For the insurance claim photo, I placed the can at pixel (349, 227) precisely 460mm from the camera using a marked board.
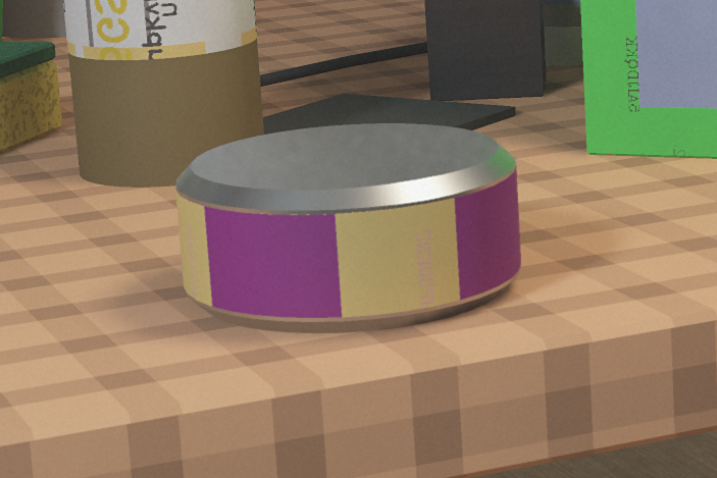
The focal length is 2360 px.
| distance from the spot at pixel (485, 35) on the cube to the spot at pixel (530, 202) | 137mm. |
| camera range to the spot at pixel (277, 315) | 467mm. |
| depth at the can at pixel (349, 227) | 460mm. |
